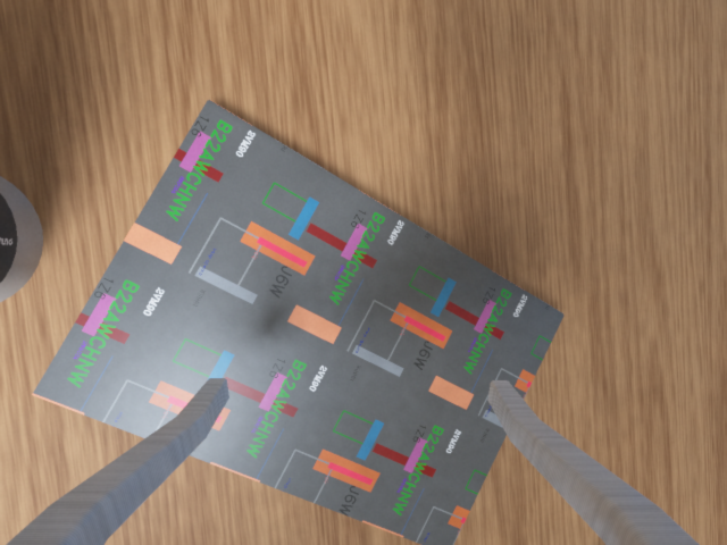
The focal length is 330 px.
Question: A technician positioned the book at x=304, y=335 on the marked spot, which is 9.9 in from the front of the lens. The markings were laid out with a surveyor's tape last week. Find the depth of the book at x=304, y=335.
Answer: 9.9 in.

